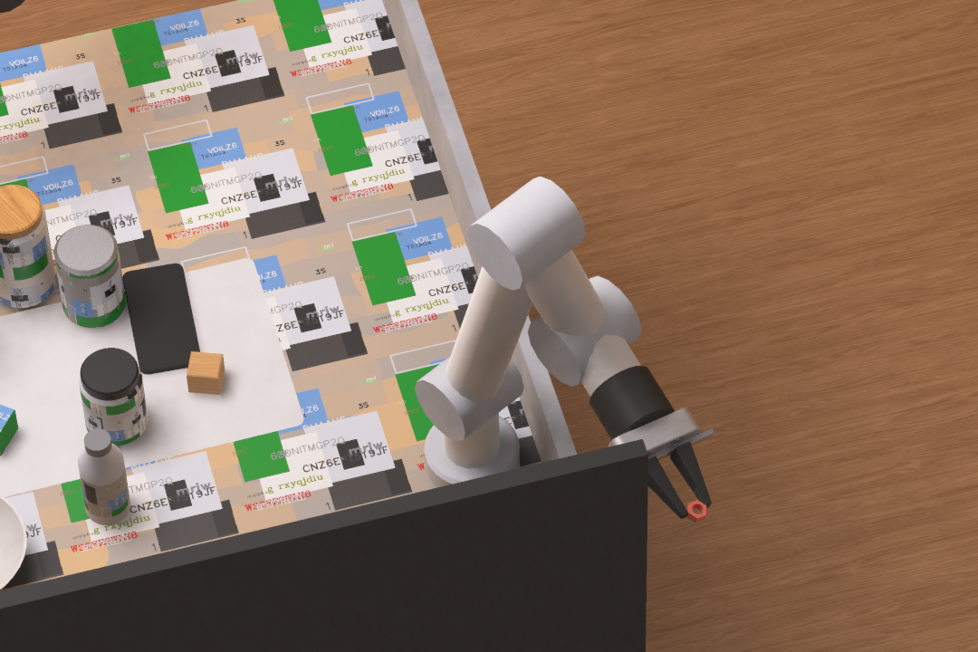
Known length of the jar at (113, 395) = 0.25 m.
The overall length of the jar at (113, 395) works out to 0.25 m.
